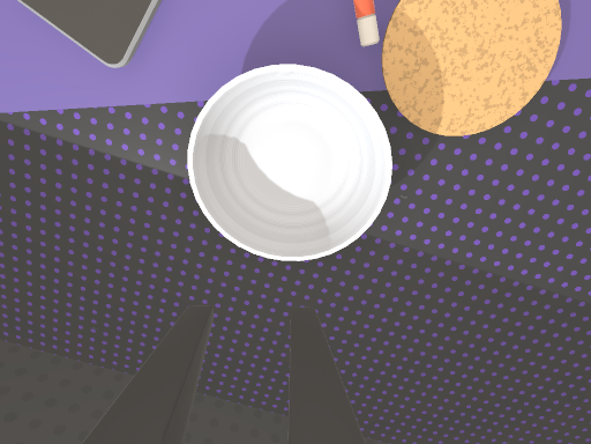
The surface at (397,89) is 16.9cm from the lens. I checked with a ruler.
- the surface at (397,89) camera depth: 16.9cm
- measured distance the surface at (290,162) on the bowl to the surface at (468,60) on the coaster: 8.9cm
